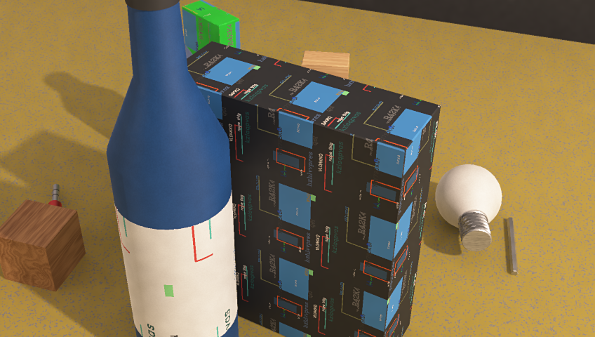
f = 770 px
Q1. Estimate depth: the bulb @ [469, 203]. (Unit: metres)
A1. 0.664m.

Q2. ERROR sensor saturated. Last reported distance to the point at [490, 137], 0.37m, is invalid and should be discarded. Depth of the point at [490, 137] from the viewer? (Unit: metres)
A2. 0.826m.

